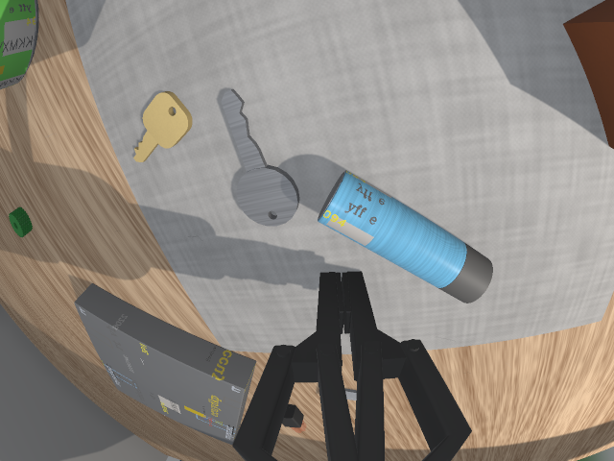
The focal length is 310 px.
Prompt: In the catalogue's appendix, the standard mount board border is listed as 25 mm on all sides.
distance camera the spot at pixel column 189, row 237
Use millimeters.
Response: Maybe 151 mm.

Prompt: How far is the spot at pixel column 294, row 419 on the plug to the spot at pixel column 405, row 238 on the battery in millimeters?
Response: approx 192 mm

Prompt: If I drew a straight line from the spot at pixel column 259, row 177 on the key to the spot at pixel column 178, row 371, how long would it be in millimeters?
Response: Estimated: 155 mm.

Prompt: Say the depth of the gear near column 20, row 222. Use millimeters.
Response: Somewhere near 180 mm.

